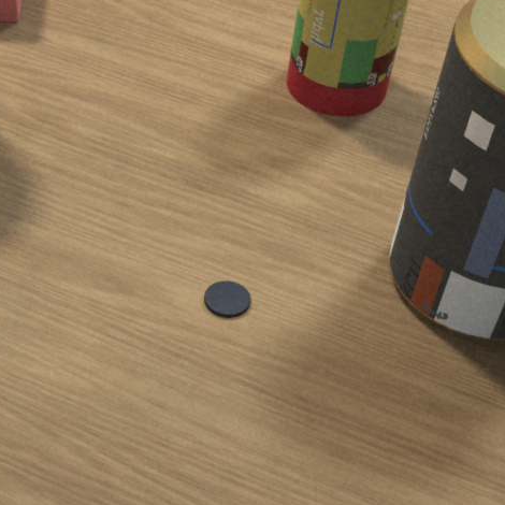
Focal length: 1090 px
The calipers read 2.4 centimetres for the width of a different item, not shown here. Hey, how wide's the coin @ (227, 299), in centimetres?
1.7 centimetres or so.
